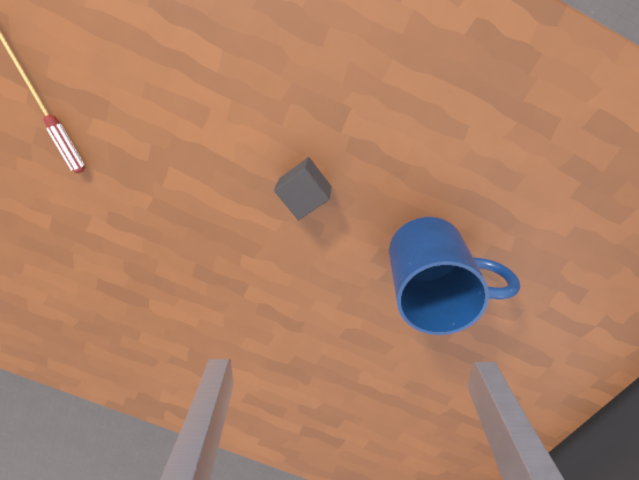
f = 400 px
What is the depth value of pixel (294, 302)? 446 mm
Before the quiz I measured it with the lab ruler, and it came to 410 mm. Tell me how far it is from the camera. 410 mm
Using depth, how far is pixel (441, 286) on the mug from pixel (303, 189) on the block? 157 mm
